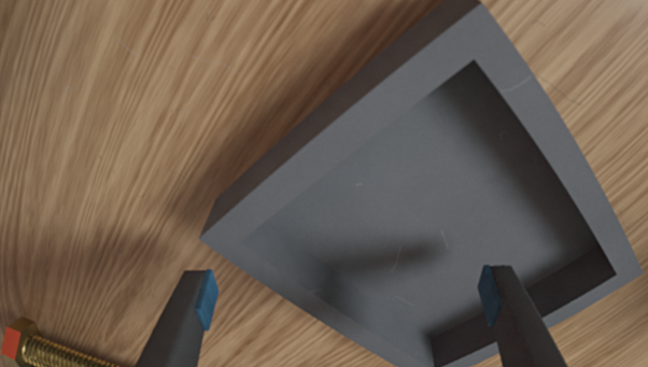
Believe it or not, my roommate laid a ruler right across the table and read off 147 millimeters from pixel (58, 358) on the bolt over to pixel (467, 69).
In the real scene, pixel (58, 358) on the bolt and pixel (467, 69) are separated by 147 millimeters, point to point.
